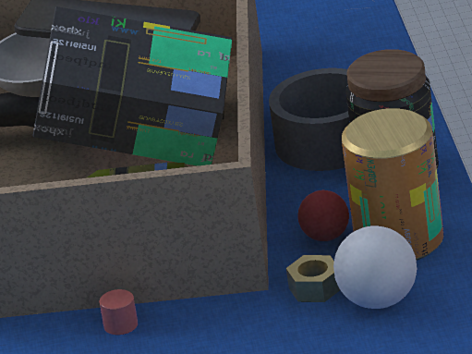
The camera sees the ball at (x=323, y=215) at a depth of 2.81 m.
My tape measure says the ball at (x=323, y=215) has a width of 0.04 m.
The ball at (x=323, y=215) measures 0.04 m across.
